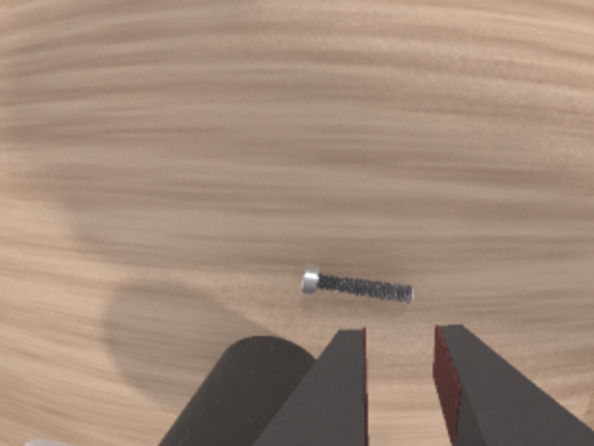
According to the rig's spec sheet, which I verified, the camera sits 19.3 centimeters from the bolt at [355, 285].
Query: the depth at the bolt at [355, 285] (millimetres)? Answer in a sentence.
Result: That's given as 193 mm.
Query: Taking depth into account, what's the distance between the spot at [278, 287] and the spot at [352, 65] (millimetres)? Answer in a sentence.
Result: I get 112 mm.
